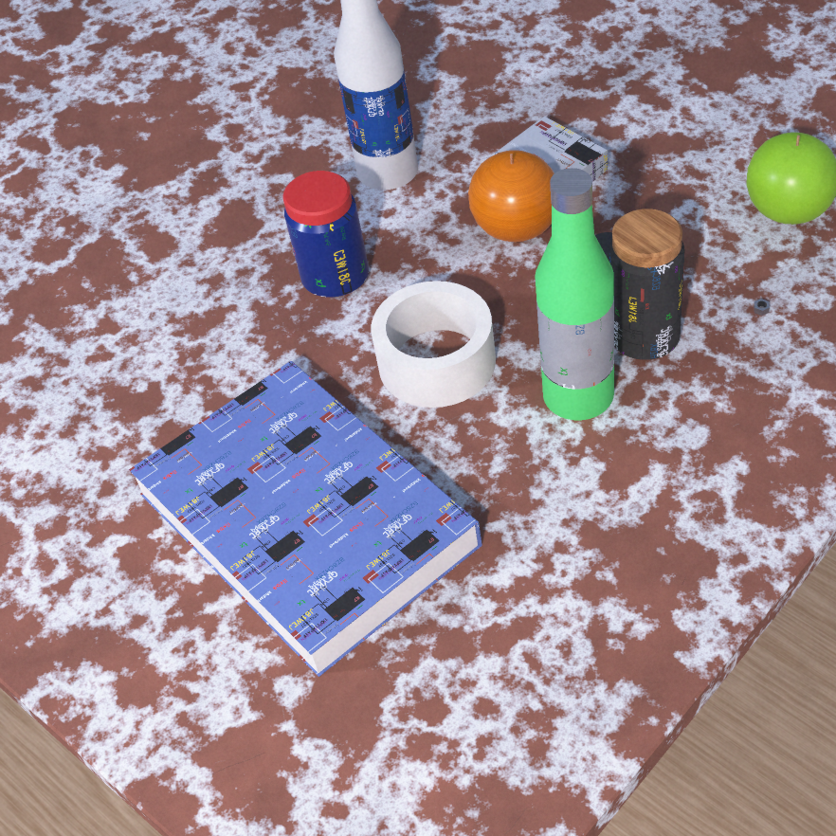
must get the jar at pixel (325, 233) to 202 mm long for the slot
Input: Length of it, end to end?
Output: around 111 mm
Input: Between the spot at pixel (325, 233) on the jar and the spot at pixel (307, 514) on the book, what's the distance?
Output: around 261 mm
